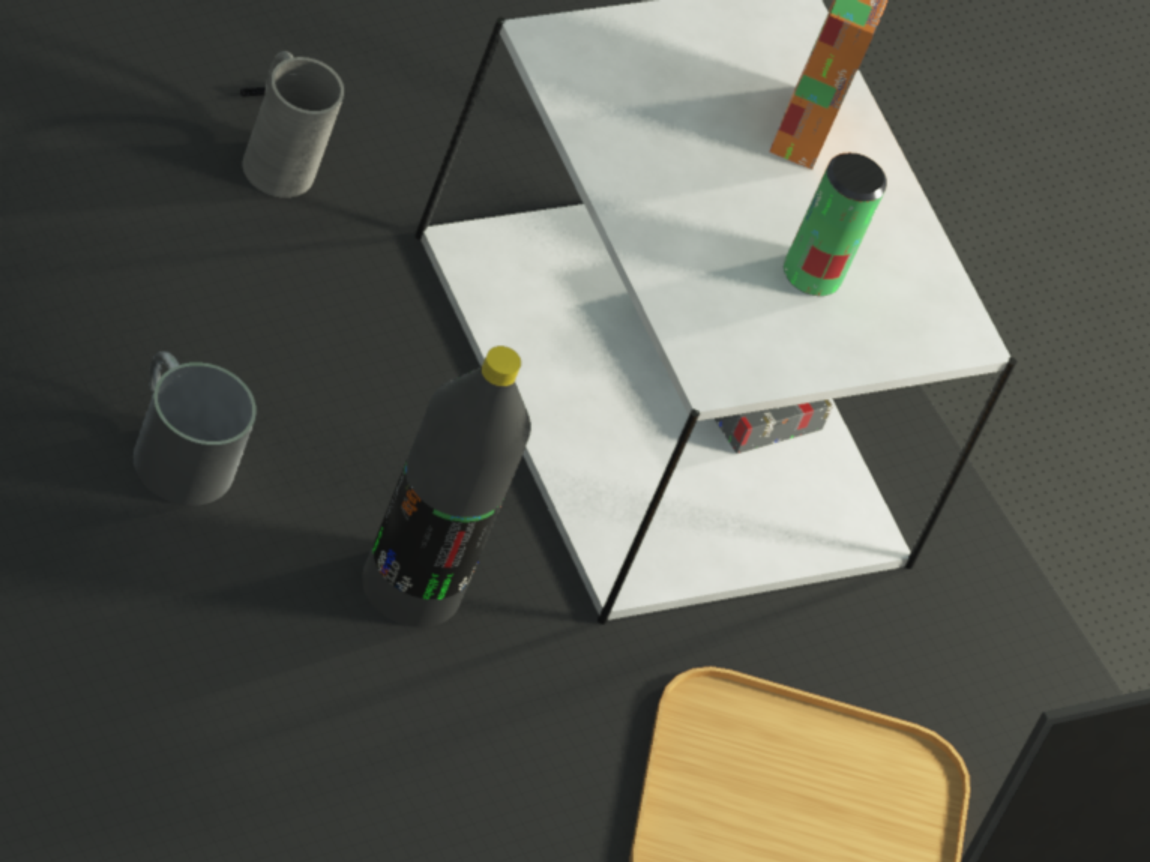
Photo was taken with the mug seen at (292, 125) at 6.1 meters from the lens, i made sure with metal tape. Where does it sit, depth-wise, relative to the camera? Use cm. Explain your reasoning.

Distance from the camera ~ 610.0 cm (given)
So the depth is 610.0 cm.
